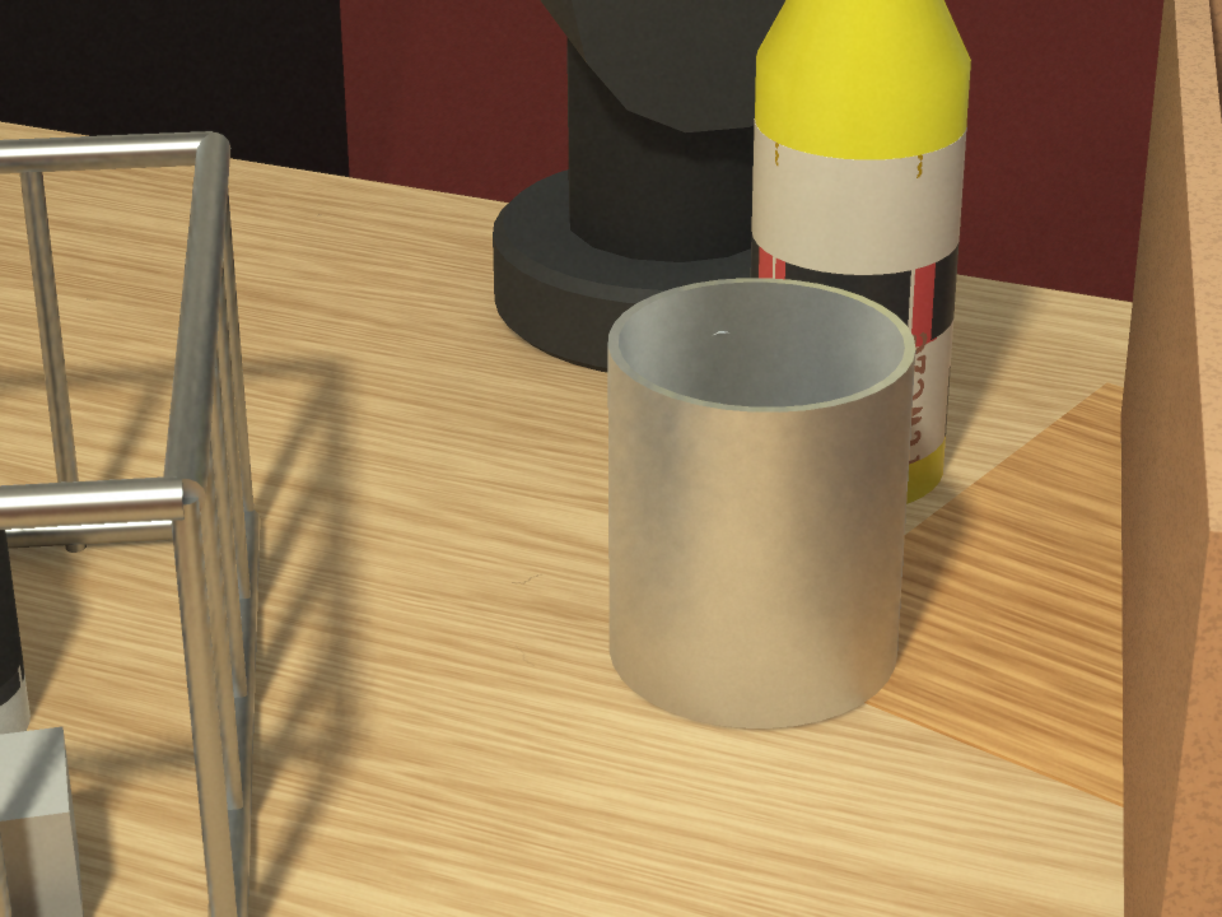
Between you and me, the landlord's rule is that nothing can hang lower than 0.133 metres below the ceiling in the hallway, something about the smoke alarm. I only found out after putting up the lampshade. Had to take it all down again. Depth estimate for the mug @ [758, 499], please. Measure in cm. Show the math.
Physical span ≈ 8.3 cm
Endpoints: (609, 503), (905, 503)
Span in pixels = 905 - 609 = 296 px
Focal length ≈ 2540 px
Depth = focal length · physical span / span in pixels = 2540 · 8.3 / 296 = 71.2 cm
